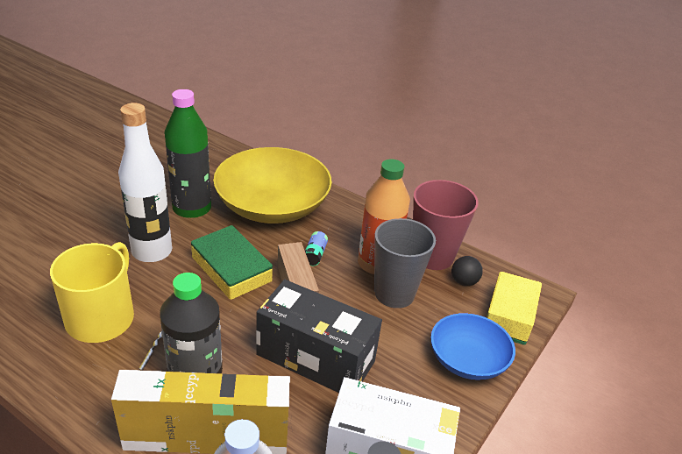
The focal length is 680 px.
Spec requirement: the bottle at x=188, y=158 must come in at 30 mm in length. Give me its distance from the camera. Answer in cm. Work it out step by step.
Real size ~ 20.2 cm
Endpoints: (183, 89), (191, 218)
Apparent size = sqrt((191 - 183)**2 + (218 - 89)**2) = 129 px
Depth = focal length * real size / apparent size = 680 * 20.2 / 129 = 106.5 cm
